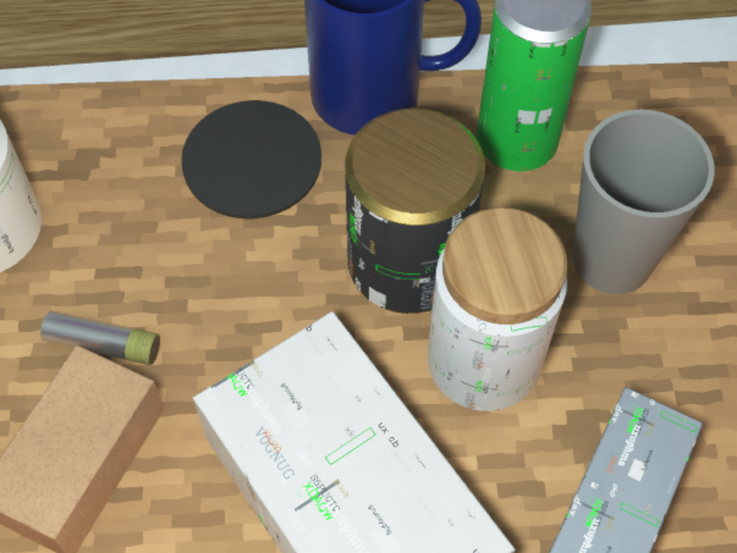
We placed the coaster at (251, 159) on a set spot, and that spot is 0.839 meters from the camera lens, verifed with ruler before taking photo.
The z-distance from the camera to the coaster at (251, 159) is 0.839 meters.
